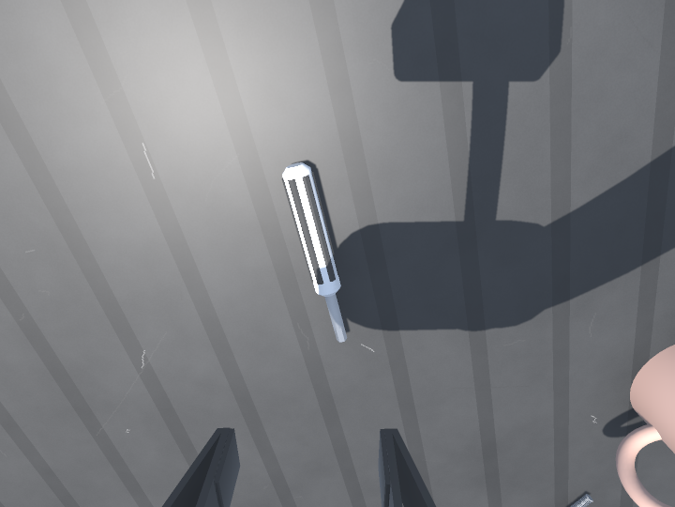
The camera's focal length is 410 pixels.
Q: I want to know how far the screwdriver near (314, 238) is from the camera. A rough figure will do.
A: Roughly 20 cm.
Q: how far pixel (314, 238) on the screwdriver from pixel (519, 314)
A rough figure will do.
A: Just about 14 cm.
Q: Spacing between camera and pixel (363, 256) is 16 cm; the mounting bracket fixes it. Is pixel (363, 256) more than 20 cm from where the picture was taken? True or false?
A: False.
